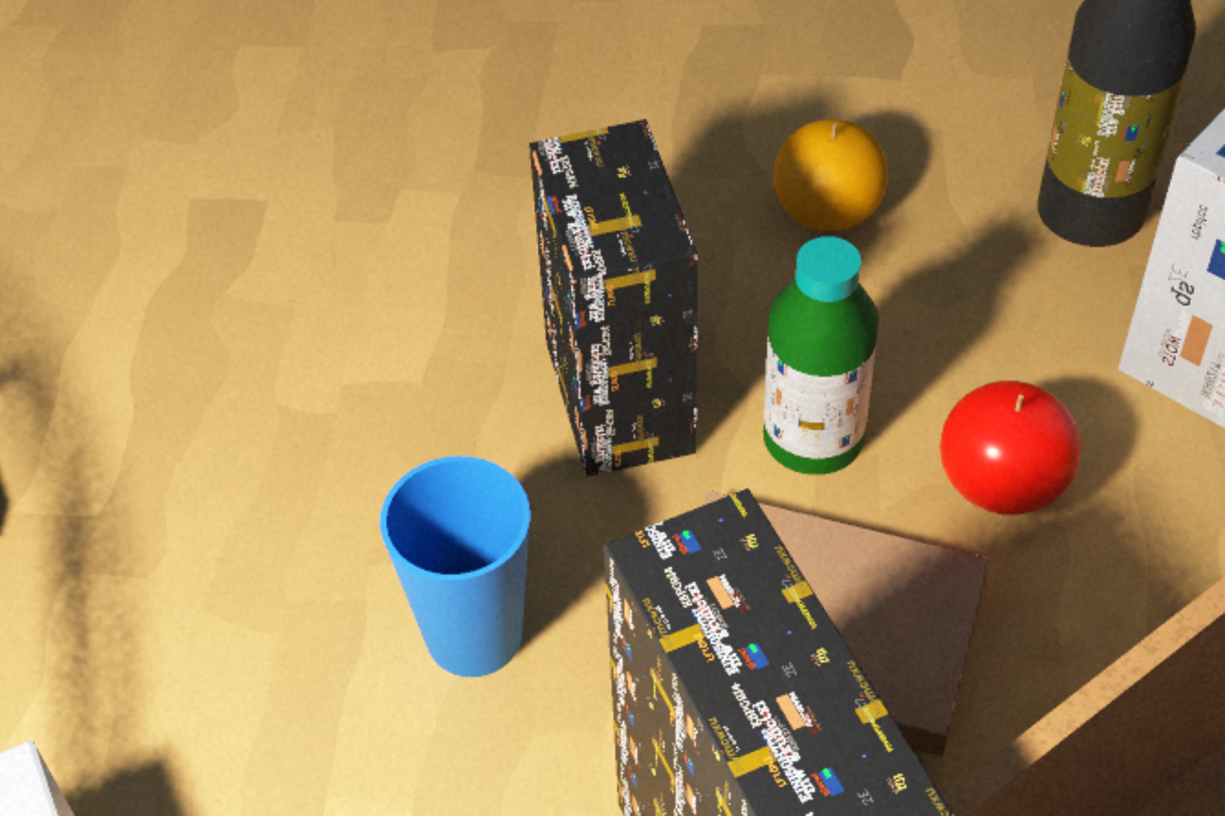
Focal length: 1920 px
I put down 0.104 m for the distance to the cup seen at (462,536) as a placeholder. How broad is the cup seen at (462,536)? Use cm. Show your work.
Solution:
Distance ≈ 87.4 cm
Endpoints: (394, 566), (526, 566)
Span in pixels = 526 − 394 = 132 px
Real span = distance × span in pixels ÷ focal length = 87.4 × 132 ÷ 1920 = 6.0 cm
